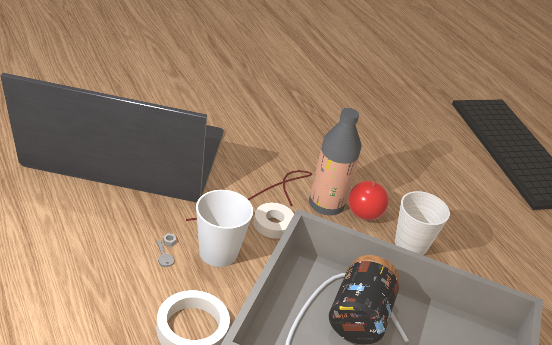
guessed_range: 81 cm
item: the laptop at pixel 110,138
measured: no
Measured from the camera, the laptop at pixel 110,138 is 113 cm away.
